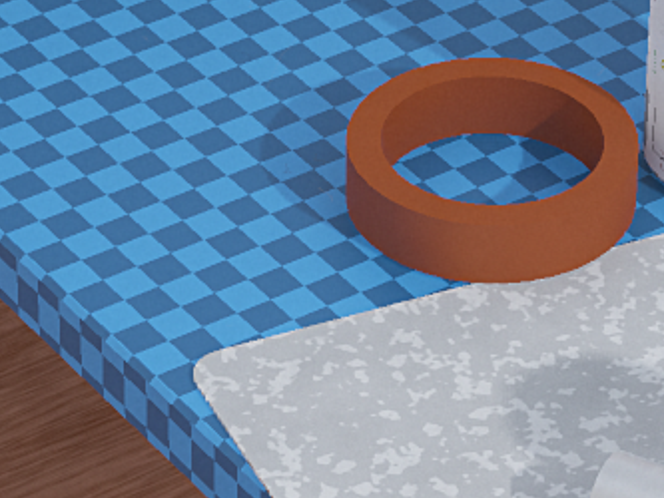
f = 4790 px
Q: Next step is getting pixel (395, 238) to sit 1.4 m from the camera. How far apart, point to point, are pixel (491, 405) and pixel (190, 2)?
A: 0.26 m.
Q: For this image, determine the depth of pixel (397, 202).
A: 1.59 m.
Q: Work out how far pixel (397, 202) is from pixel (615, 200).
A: 0.07 m.
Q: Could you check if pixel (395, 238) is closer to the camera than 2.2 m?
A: Yes.
